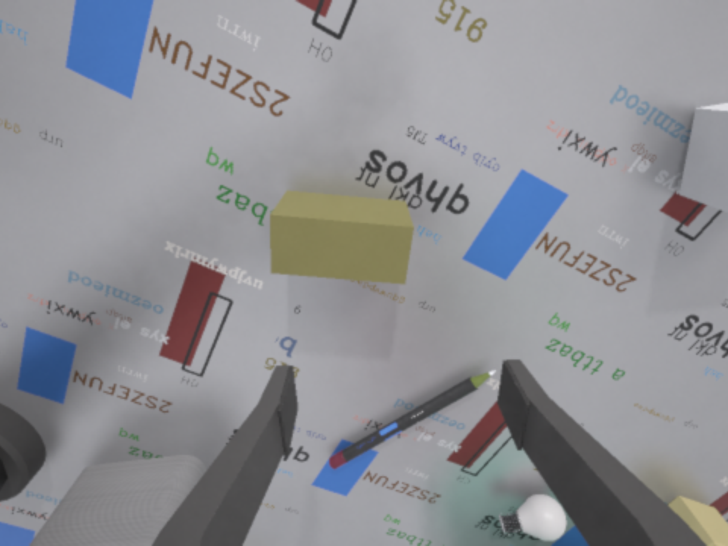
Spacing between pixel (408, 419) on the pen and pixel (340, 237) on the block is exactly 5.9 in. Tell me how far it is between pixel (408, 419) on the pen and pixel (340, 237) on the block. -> 5.9 in
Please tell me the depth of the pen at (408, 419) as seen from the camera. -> 10.4 in
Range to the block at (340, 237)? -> 6.8 in
